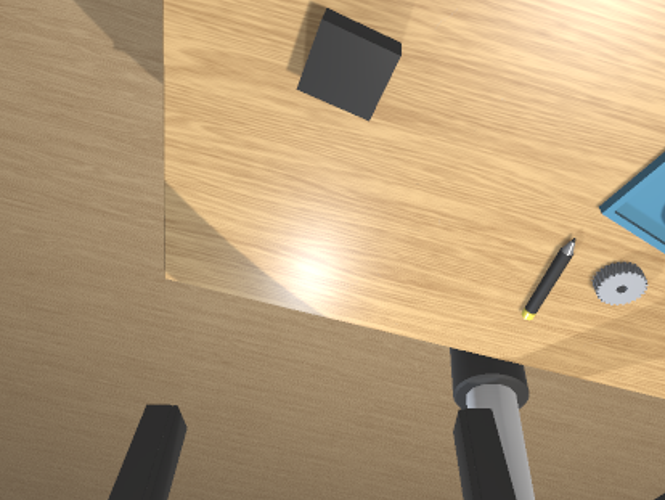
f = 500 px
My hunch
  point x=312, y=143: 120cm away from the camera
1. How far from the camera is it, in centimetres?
about 43.3 cm
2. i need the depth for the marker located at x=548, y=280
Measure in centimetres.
about 48.3 cm
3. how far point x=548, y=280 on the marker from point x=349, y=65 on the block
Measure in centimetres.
about 28.5 cm
